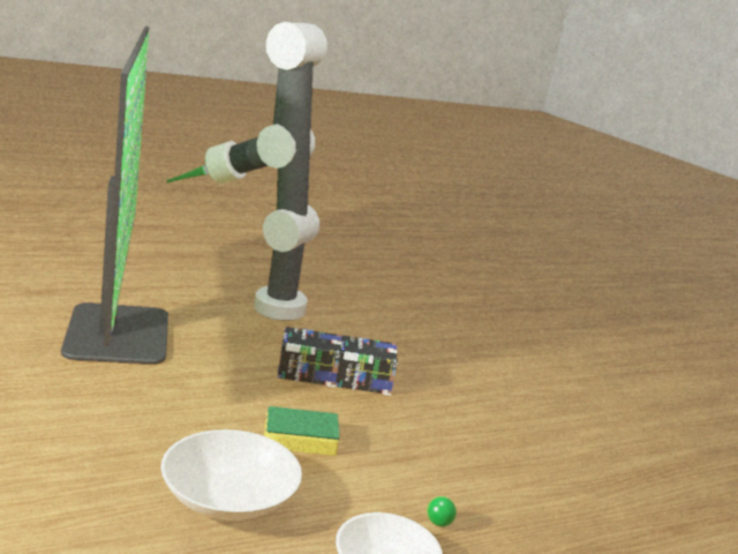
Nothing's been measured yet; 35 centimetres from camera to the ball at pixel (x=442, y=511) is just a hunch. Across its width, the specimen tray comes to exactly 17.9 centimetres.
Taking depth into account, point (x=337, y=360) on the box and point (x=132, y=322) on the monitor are 39.2 centimetres apart.
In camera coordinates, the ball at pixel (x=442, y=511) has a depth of 107.1 centimetres.
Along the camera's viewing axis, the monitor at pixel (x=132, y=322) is 148.2 centimetres out.
